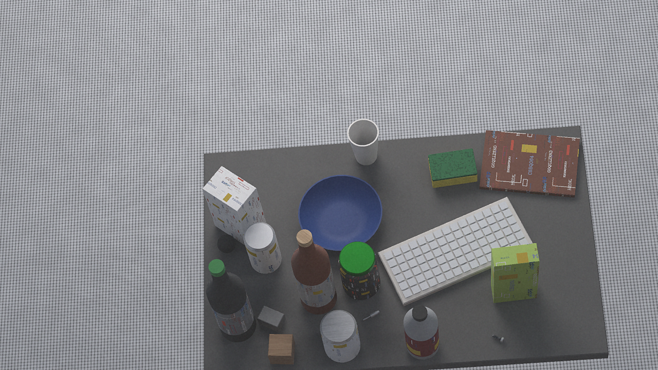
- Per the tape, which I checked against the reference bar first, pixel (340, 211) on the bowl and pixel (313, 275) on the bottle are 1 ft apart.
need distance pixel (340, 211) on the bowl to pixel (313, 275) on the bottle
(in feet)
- I get 1 ft.
